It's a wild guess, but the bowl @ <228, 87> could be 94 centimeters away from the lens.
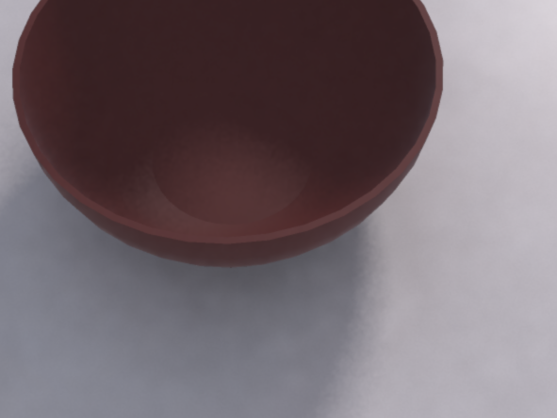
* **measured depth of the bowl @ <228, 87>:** 70.9 centimeters.
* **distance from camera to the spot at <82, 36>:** 68.1 centimeters.
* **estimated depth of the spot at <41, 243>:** 66.6 centimeters.
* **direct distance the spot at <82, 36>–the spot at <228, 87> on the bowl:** 7.2 centimeters.
